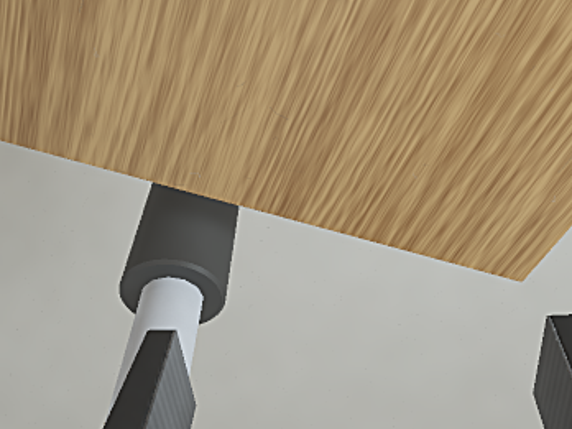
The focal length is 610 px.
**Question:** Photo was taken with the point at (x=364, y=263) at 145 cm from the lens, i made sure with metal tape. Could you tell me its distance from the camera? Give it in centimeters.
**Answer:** 145 cm

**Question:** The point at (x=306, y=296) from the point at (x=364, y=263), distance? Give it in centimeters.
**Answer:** Around 18 cm

